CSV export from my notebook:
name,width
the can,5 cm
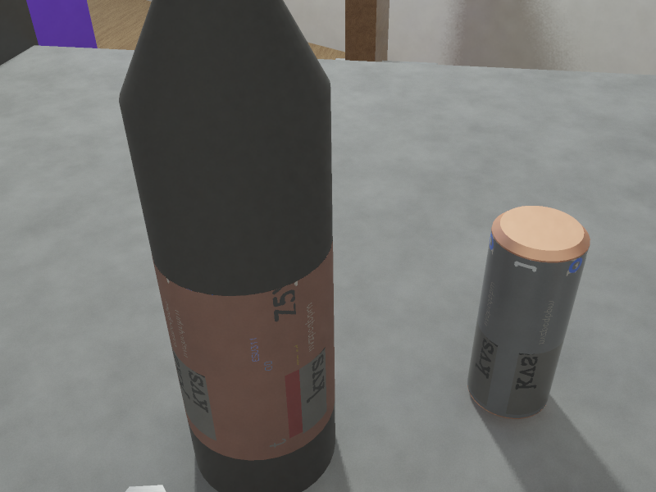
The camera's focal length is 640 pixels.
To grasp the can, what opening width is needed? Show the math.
Actual size = 5.0 cm (from the question)
There's nothing to calculate: the width is 5.0 cm.
